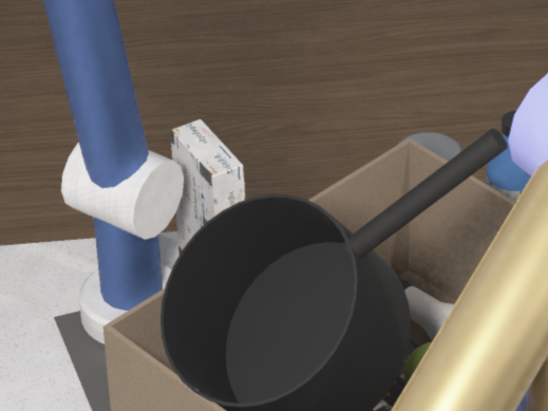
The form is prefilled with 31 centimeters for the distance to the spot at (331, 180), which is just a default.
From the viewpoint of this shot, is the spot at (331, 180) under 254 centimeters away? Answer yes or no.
No
